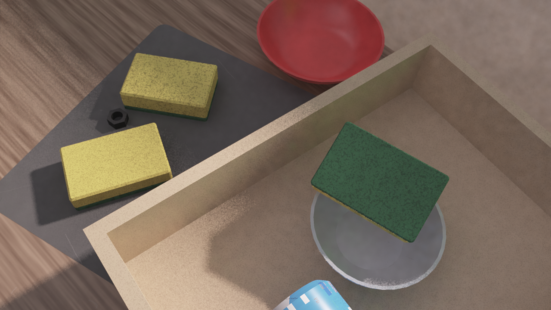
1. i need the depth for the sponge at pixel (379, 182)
The camera is 41.7 cm from the sponge at pixel (379, 182).
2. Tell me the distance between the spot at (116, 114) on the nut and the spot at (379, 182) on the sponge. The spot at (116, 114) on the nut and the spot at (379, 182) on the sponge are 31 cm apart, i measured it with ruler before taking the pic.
I get 31 cm.
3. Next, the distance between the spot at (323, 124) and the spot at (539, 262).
I get 26.1 cm.
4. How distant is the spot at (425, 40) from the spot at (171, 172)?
I get 31.7 cm.
